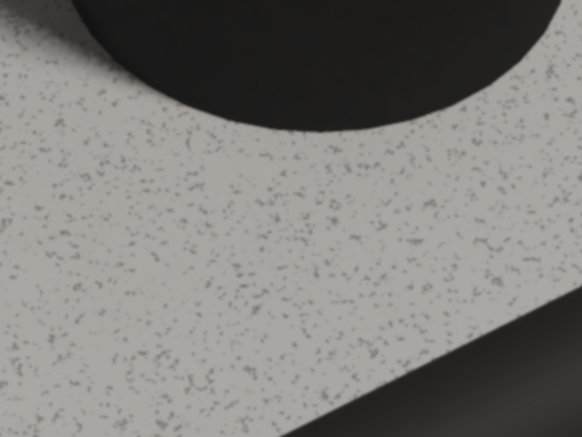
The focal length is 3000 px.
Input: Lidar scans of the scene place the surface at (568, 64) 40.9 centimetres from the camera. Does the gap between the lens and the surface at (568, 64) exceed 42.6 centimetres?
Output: Nope.
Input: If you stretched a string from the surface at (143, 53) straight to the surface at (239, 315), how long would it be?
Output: 4.2 centimetres.
